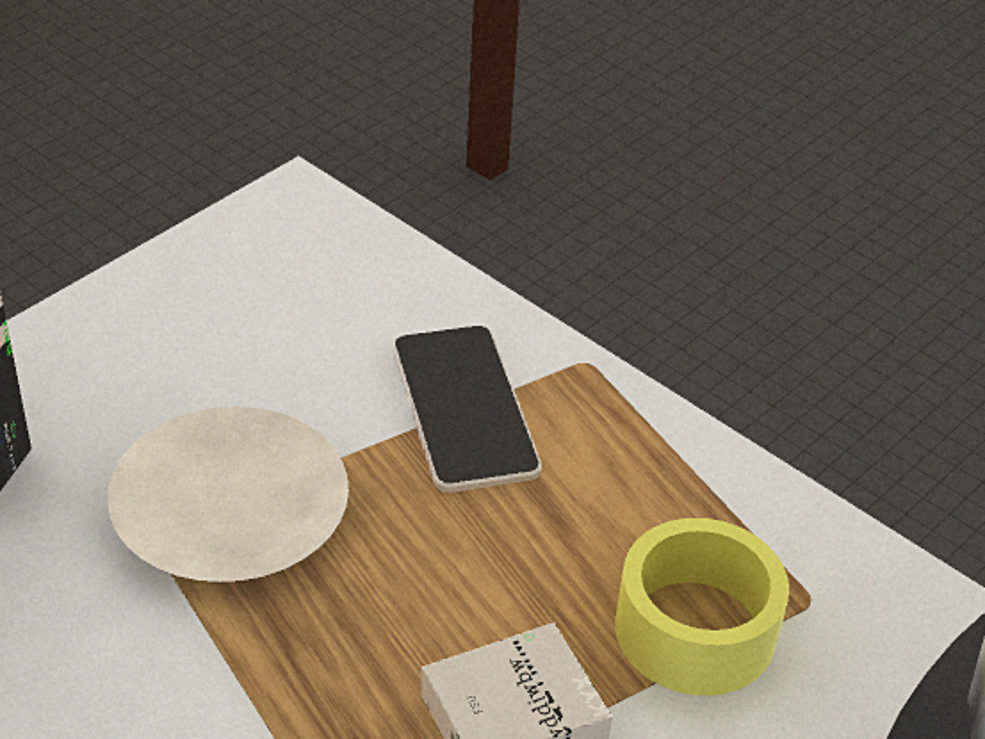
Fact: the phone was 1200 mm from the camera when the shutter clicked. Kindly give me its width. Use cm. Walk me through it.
Distance from the camera ≈ 120.0 cm, as given
Opposite edges: (415, 424), (513, 393)
Apparent size = sqrt((513 - 415)^2 + (424 - 393)^2) = 103 px
Focal length ≈ 1750 px
True size = distance from the camera * apparent size / focal length = 120.0 * 103 / 1750 = 7.1 cm
